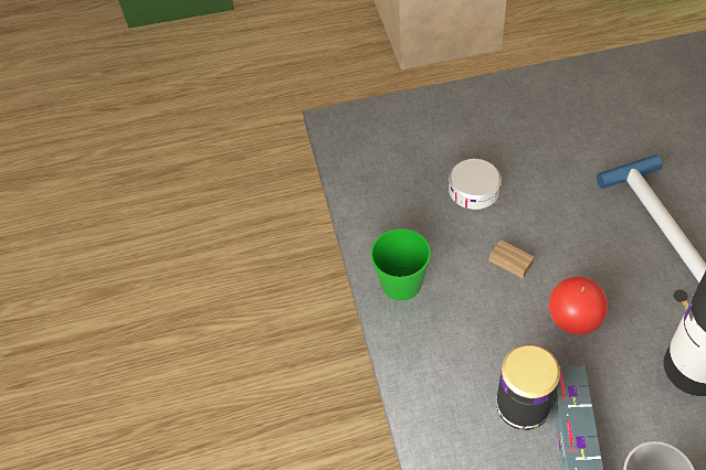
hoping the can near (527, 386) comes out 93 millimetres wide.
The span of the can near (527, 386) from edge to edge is 70 millimetres.
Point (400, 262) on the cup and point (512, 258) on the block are 169 millimetres apart.
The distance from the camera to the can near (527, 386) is 1039 millimetres.
